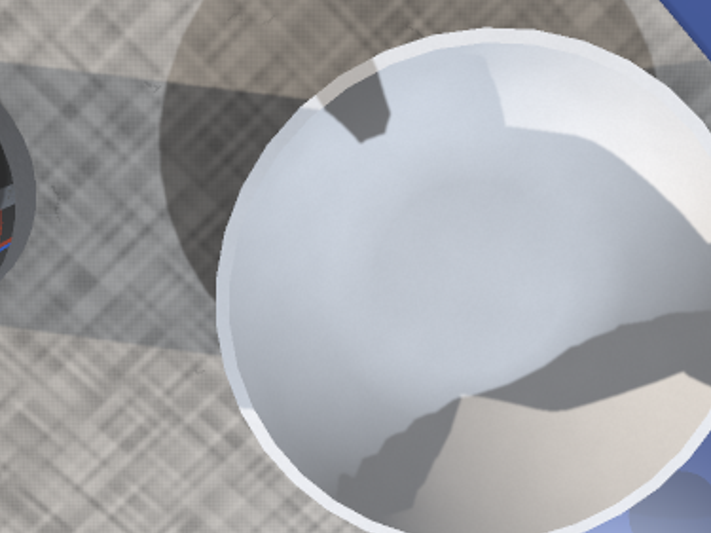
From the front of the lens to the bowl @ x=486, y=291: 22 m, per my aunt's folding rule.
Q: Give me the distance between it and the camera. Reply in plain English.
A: Roughly 22.4 centimeters. The 22 m figure must have the wrong number or unit.
